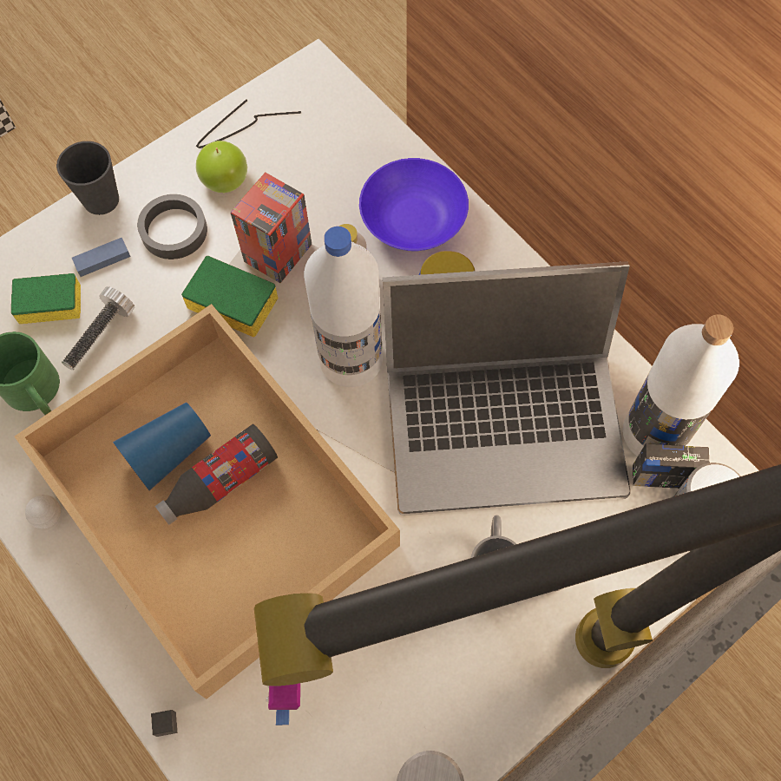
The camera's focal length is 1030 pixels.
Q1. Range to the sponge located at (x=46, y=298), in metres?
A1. about 1.4 metres

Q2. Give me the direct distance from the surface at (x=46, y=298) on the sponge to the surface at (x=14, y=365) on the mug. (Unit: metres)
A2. about 0.1 metres

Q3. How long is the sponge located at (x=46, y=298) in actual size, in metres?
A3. about 0.1 metres

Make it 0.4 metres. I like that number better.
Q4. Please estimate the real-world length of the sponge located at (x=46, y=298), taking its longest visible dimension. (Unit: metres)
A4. about 0.1 metres

